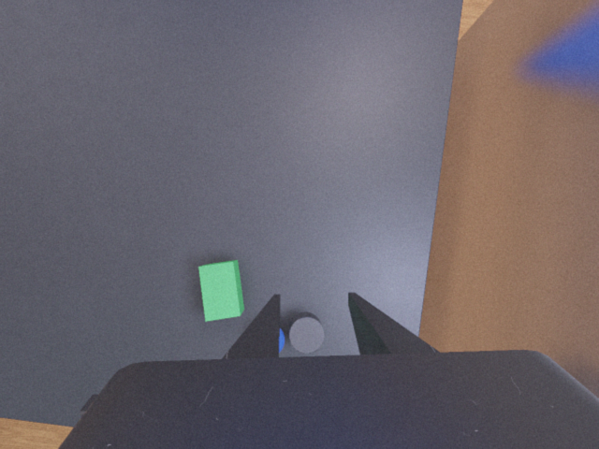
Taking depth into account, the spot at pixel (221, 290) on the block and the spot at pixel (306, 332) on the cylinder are 11.8 cm apart.
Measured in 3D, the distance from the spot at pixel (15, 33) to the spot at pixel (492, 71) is 105.5 cm.
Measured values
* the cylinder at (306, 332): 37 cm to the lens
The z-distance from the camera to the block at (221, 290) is 36.1 cm.
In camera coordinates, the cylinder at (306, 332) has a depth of 37 cm.
